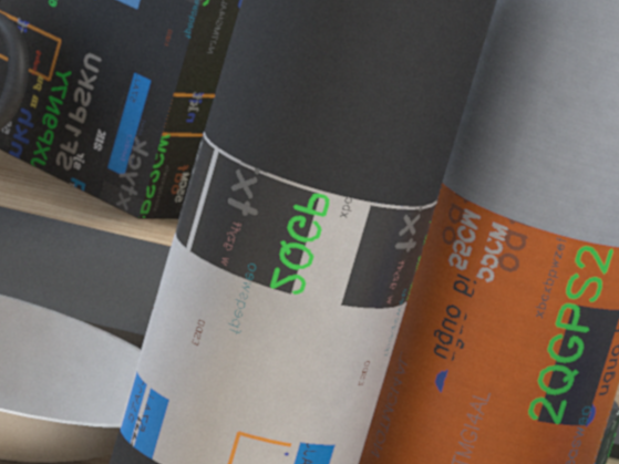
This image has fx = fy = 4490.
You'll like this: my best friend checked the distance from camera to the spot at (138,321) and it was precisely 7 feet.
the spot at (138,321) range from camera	7 feet
